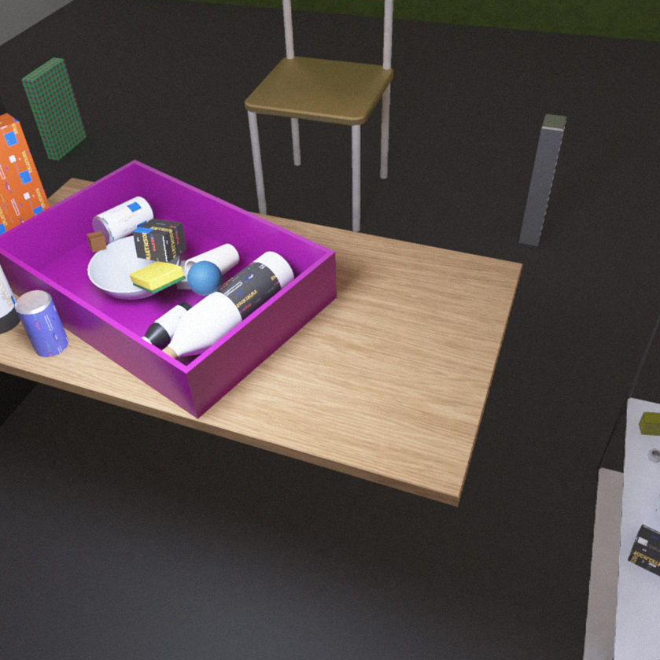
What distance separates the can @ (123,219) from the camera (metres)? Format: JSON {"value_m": 1.51}
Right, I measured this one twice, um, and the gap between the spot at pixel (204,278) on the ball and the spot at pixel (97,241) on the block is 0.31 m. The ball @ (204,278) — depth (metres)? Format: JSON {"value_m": 1.26}
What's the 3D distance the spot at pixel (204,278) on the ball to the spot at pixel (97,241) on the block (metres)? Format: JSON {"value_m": 0.31}
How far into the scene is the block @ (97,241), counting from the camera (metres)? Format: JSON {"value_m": 1.42}
